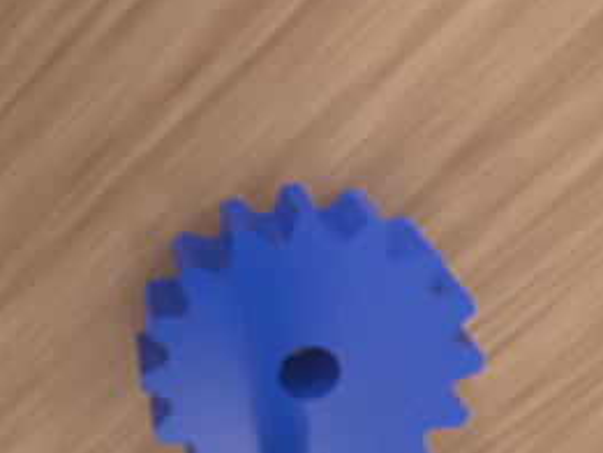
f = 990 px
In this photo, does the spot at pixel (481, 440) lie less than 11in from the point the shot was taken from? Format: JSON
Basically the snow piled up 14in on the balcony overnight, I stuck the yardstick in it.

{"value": true}

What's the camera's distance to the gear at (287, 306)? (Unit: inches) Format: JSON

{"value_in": 6}

